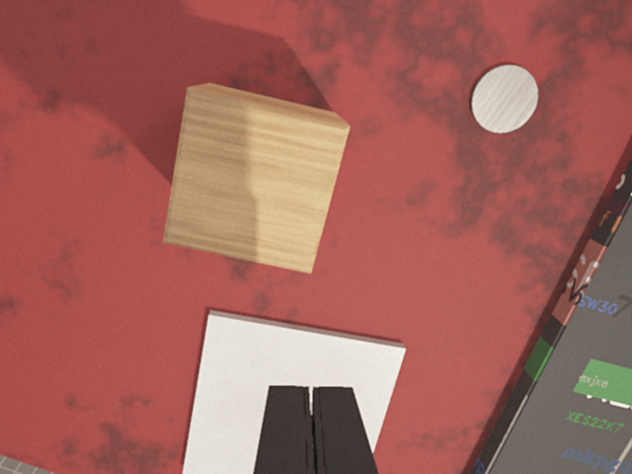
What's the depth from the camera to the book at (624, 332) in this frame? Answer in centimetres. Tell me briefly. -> I'd say 20.6 cm.
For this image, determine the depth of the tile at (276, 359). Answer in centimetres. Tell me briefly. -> Maybe 20.7 cm.
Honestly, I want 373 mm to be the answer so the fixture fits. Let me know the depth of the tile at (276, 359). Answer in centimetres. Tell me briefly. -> It's 20.7 cm away.
